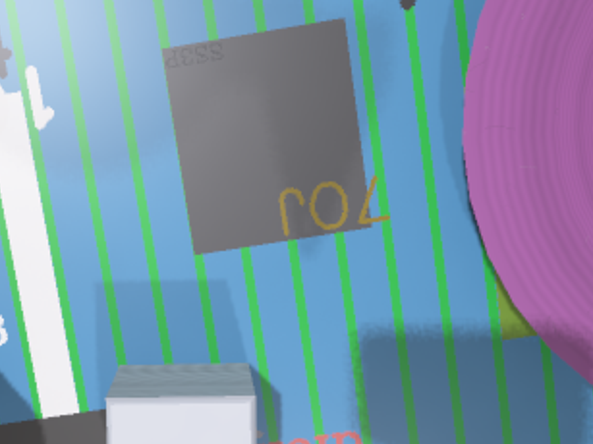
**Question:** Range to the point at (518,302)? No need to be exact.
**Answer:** I'd estimate 8 inches.

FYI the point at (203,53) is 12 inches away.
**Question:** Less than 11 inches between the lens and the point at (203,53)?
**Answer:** no

